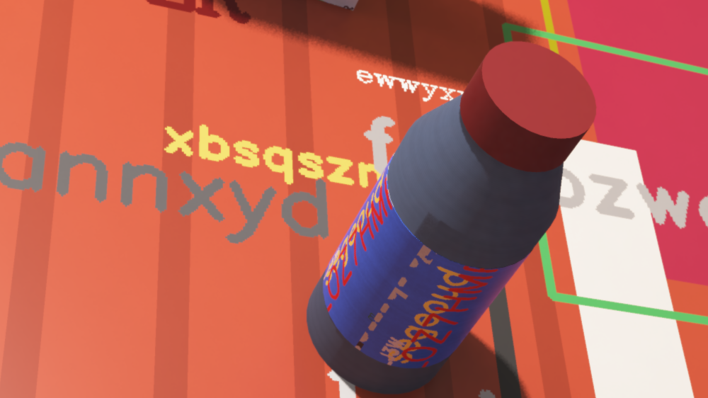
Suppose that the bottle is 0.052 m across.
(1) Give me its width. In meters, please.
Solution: 0.052 m
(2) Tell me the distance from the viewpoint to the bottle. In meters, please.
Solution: 0.417 m
